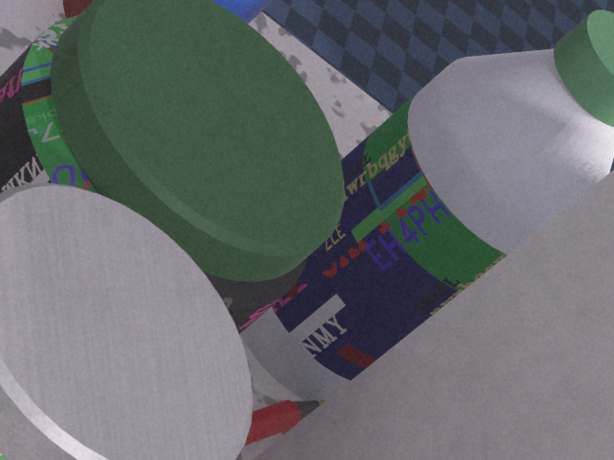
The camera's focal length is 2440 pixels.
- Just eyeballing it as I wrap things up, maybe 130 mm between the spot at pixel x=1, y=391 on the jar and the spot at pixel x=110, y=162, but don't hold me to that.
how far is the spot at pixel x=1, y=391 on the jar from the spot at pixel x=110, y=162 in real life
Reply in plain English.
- 104 mm or so.
